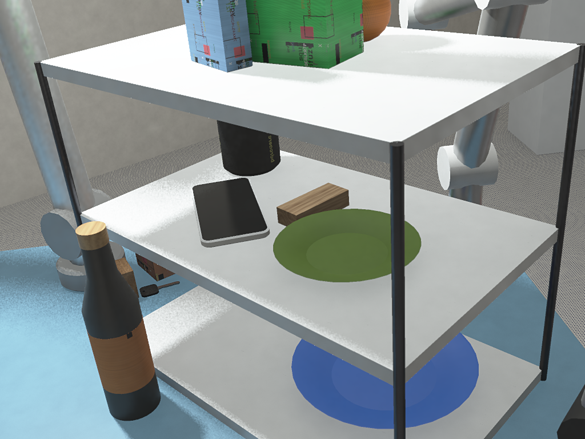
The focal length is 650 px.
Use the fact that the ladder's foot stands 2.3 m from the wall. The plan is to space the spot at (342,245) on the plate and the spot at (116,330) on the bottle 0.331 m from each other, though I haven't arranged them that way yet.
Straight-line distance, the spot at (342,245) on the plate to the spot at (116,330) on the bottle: 0.252 m.
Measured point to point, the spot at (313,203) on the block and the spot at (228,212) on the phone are 0.096 m apart.
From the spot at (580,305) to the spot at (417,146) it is 2.009 m.
